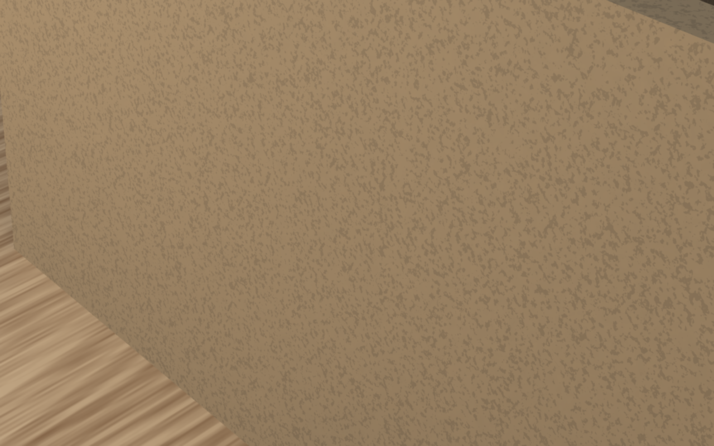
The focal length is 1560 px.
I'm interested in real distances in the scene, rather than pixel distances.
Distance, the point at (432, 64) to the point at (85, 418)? Straight line: 12.6 centimeters.
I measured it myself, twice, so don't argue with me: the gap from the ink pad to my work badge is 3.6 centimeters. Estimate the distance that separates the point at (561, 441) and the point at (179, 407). Looks like 11.2 centimeters.
